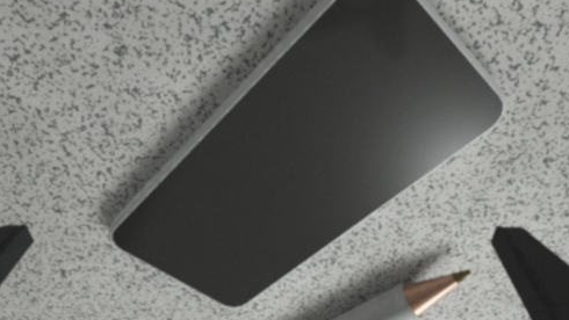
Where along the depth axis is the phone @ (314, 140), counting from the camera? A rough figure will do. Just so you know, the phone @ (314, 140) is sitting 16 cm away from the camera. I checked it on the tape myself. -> 16 cm
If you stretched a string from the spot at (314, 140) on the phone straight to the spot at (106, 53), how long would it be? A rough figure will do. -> 8 cm
